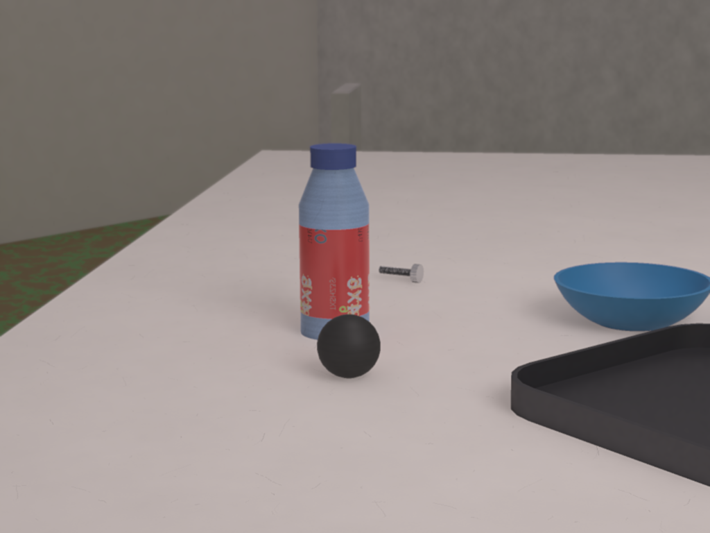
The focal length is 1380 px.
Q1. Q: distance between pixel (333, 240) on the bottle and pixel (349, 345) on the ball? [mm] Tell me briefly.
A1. Close to 105 millimetres.

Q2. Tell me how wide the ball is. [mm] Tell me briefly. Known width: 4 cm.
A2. 40 millimetres

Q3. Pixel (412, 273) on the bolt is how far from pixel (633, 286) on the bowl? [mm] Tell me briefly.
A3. 183 millimetres

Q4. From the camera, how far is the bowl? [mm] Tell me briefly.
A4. The camera is 1053 millimetres from the bowl.

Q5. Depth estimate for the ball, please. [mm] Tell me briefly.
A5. That's 863 millimetres.

